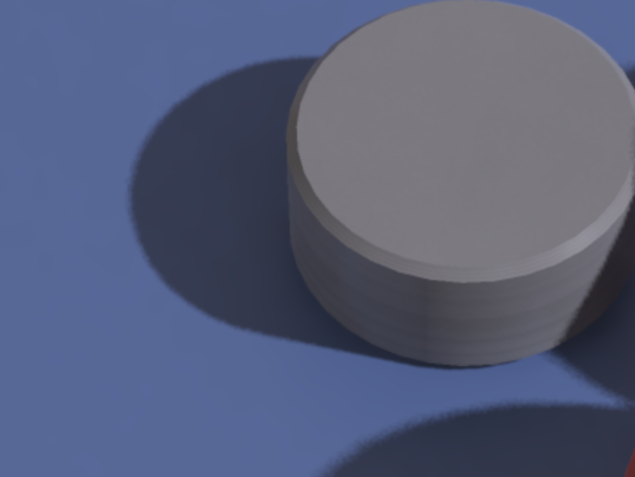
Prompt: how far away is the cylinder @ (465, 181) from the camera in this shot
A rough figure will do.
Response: The cylinder @ (465, 181) is at a depth of 58 cm.

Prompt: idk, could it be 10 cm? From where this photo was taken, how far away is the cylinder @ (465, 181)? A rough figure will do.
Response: The cylinder @ (465, 181) sits 58 cm from the camera.

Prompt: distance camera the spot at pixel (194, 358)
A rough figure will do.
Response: Relative to the camera, the spot at pixel (194, 358) sits at a depth of 59 cm.

